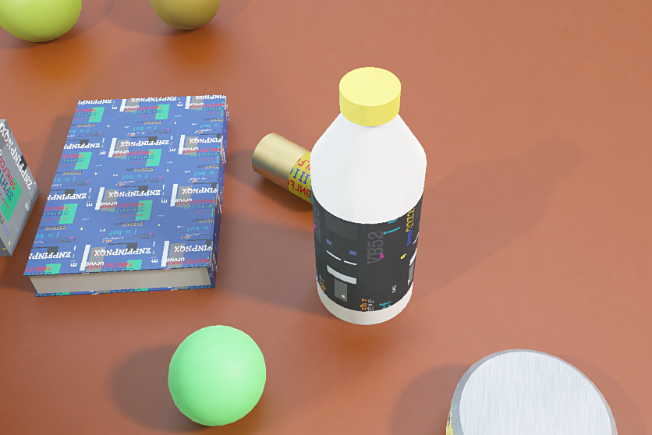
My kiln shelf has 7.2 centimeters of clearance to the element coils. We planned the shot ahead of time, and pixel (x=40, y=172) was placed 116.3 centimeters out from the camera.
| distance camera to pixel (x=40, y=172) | 116.3 centimeters |
